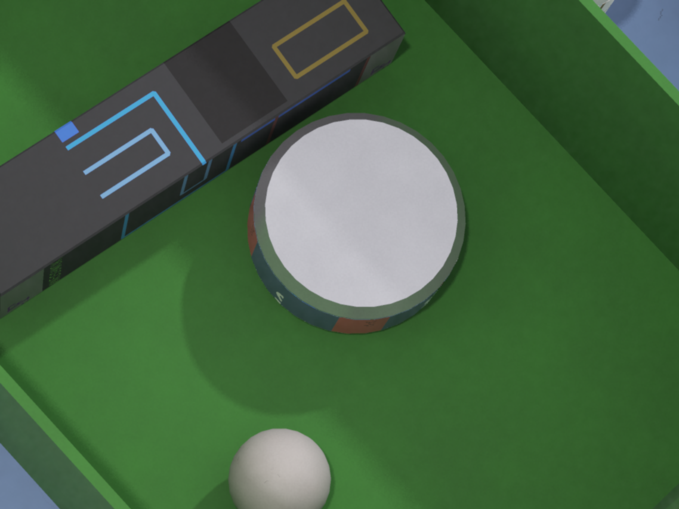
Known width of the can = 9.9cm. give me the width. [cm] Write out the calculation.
True span ≈ 9.9 cm, as given
So the width is 9.9 cm.
